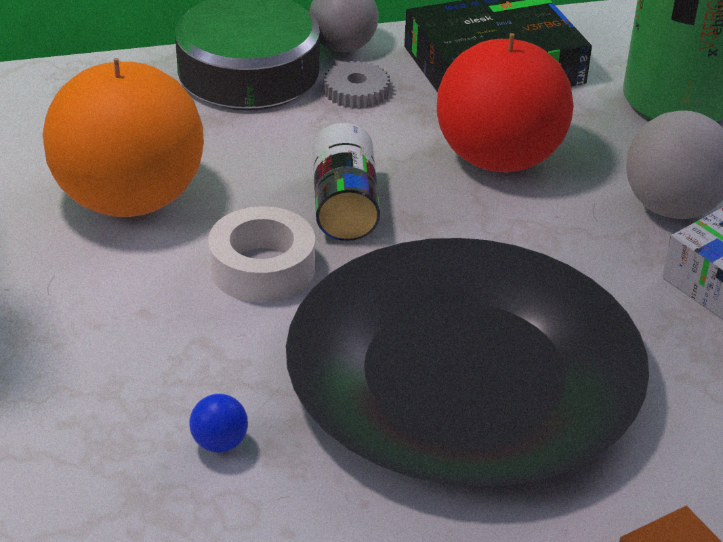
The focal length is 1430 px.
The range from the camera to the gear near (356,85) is 83.9 cm.
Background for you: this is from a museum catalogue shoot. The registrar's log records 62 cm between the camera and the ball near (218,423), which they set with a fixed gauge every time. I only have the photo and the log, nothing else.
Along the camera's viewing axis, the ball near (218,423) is 62 cm out.
